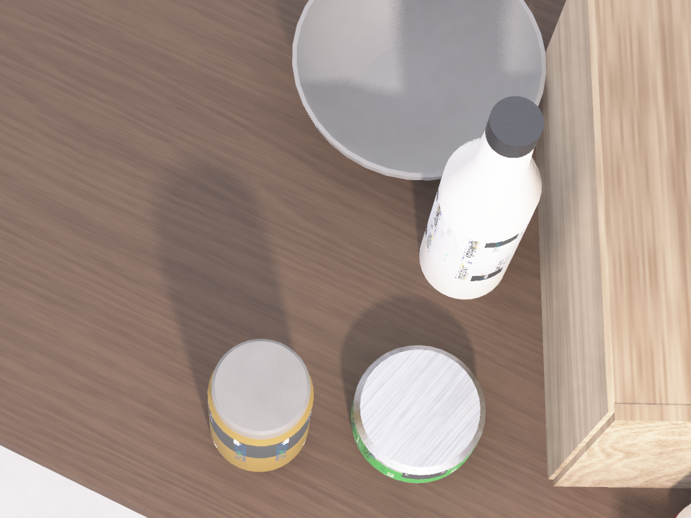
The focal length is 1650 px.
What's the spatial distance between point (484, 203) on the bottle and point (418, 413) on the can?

Approx. 15.9 cm.

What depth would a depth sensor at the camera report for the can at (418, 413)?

Approx. 104.9 cm.

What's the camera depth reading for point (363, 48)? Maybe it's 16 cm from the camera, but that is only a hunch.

Approx. 116.2 cm.

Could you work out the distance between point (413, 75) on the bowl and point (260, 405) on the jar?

Approx. 30 cm.

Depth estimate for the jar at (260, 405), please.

Approx. 97.5 cm.

